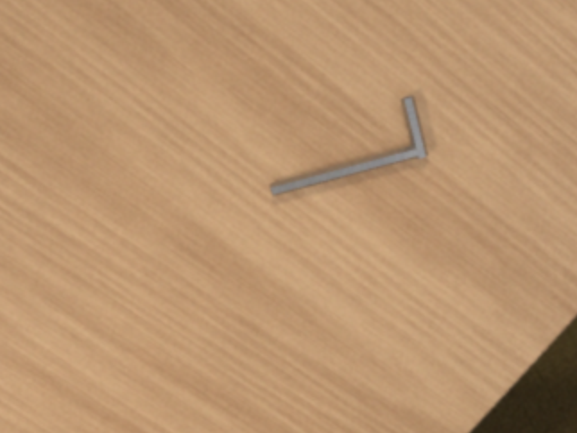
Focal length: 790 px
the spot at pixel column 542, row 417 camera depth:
1.03 m
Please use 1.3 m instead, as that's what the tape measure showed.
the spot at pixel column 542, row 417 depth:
1.3 m
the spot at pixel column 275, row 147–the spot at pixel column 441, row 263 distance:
0.13 m
